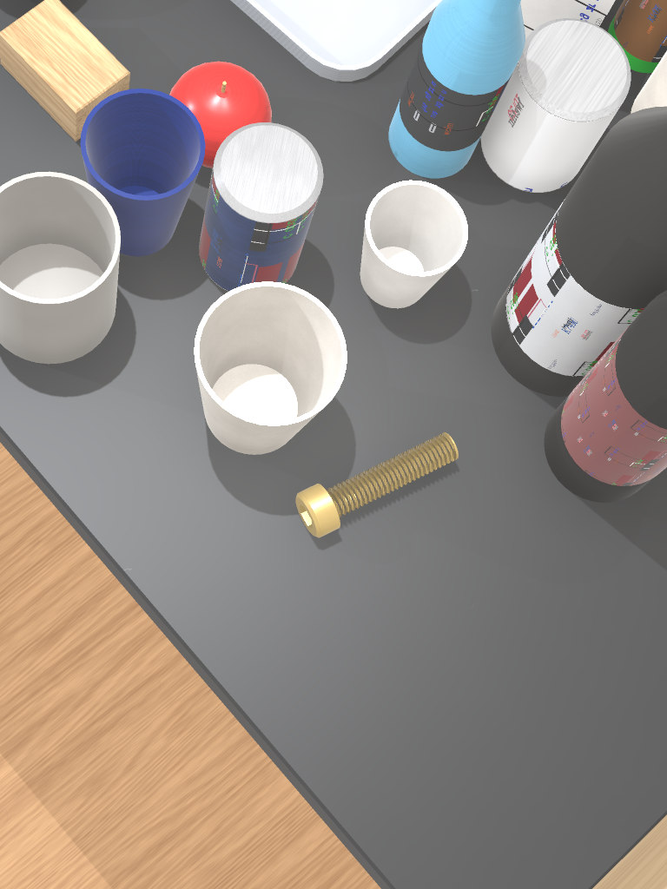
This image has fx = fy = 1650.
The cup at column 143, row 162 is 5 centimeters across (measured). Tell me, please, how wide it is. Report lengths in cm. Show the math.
Actual size ≈ 5.0 cm (your figure)
There's nothing to calculate: the width is 5.0 cm.
